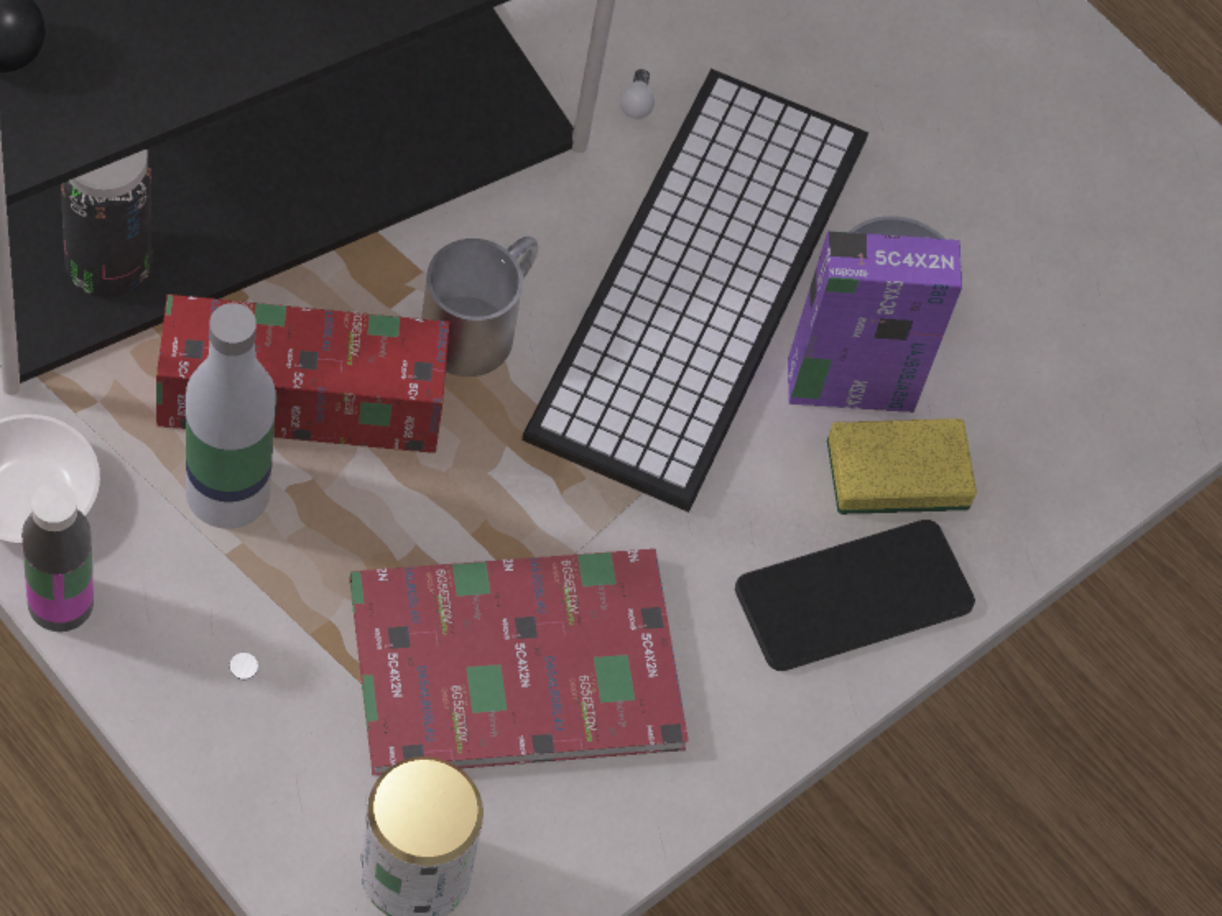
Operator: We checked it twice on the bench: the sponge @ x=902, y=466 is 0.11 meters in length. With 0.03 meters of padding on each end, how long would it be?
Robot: 0.17 meters
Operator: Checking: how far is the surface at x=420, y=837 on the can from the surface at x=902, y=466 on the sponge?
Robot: approximately 0.53 meters
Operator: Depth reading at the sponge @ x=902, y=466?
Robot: approximately 2.59 meters
